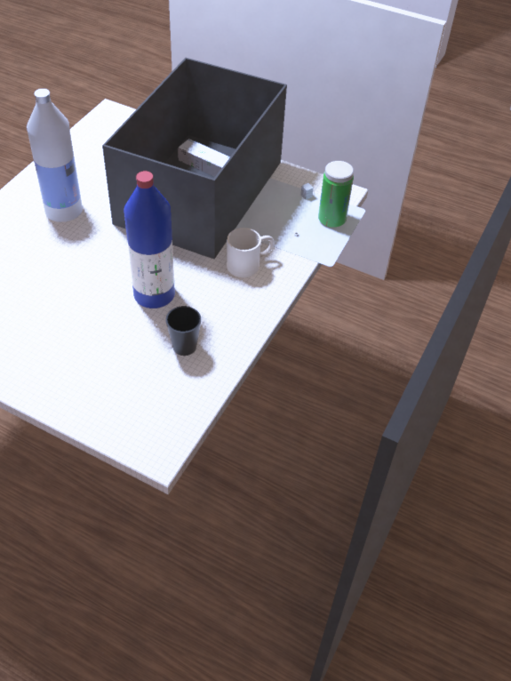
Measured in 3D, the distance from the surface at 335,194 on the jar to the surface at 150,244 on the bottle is 0.46 m.
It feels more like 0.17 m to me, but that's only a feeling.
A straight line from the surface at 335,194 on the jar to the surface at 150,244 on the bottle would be 0.46 m long.
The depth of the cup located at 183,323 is 1.55 m.
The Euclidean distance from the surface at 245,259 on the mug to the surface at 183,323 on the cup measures 0.21 m.
